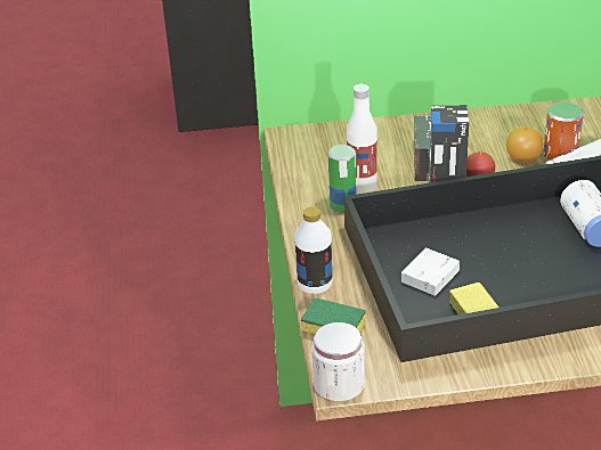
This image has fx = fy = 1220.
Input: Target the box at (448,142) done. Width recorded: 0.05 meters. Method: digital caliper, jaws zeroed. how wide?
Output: 0.05 meters.
